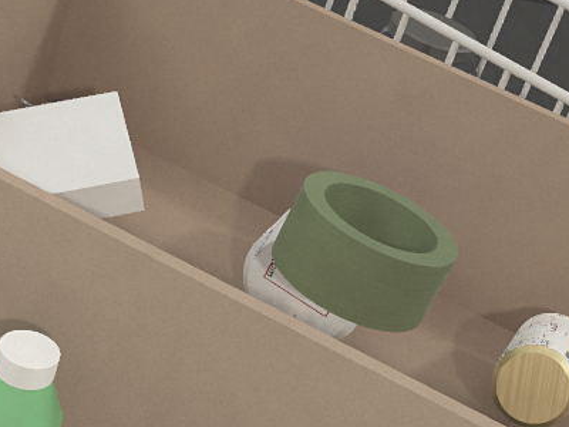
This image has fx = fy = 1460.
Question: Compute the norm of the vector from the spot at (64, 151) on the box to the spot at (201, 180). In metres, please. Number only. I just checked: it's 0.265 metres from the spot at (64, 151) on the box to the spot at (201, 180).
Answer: 0.265

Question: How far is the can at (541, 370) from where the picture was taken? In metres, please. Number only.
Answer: 0.932

